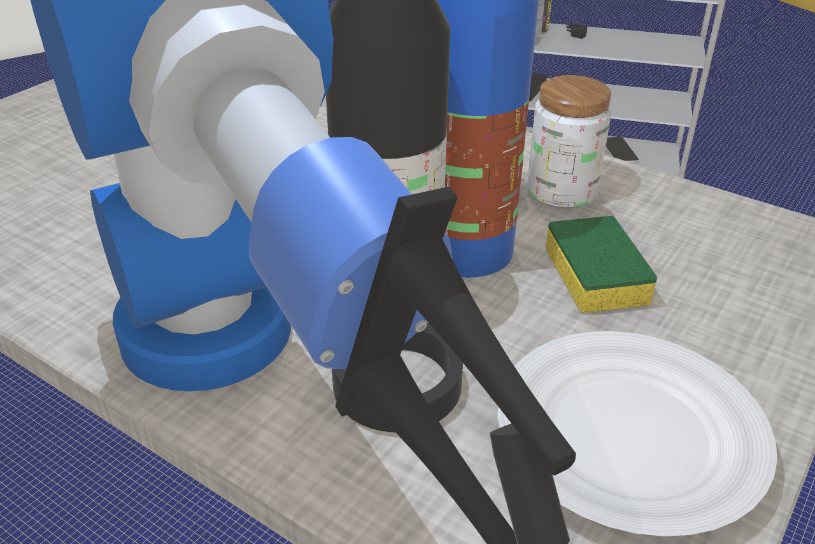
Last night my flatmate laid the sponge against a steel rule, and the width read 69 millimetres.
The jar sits 757 millimetres from the camera.
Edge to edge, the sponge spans 69 millimetres.
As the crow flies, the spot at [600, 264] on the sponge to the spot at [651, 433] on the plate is 165 millimetres.
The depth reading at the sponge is 681 millimetres.
